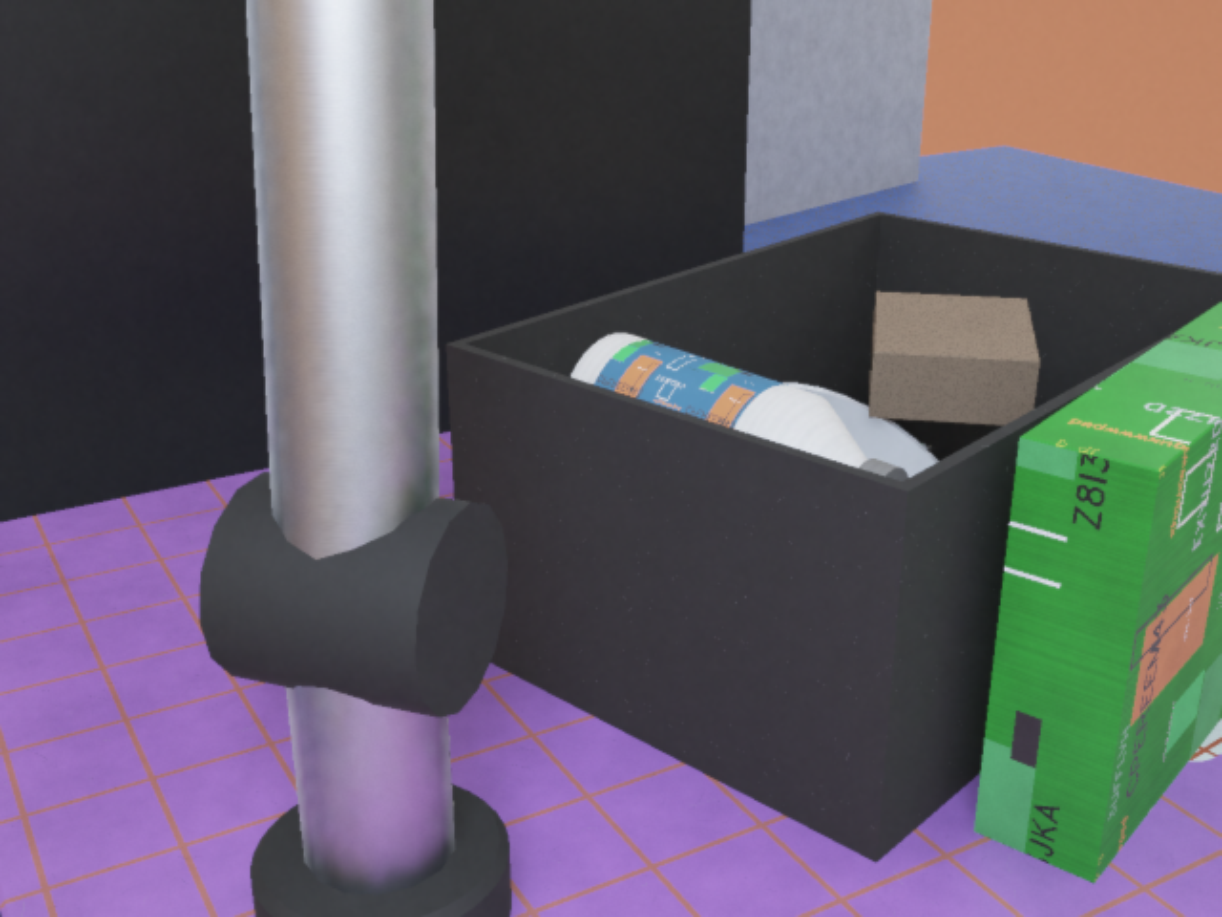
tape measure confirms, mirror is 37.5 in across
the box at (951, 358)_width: 3.4 in
